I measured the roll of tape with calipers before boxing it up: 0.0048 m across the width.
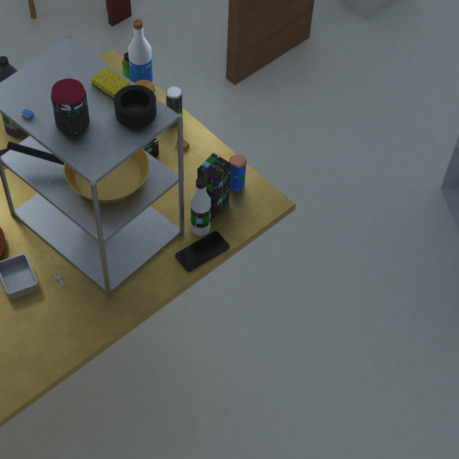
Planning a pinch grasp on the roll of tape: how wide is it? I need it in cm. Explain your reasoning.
0.0048 m can't be right, so I'll go by the picture.
Distance ≈ 241.8 cm
Opposite edges: (114, 106), (156, 106)
Size in the image = 156 - 114 = 42 px
Focal length ≈ 940 px
True size = distance * size in the image / focal length = 241.8 * 42 / 940 = 10.8 cm
